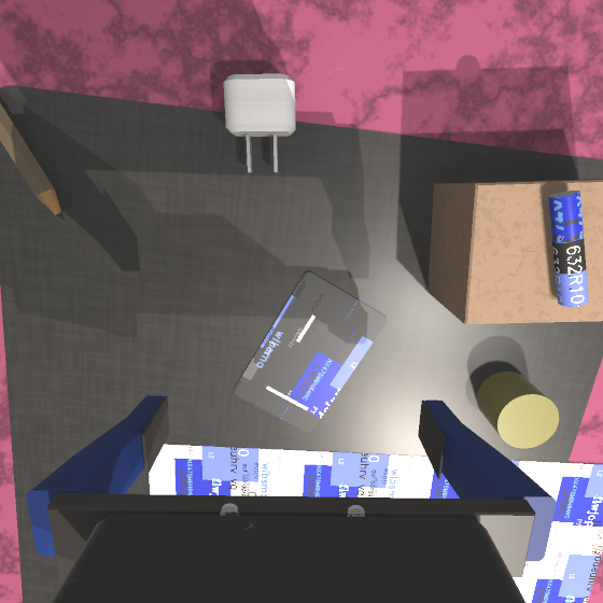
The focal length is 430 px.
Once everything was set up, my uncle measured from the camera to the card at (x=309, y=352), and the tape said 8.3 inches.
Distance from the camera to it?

8.3 inches

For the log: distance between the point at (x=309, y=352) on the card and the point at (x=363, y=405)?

about 1.6 inches

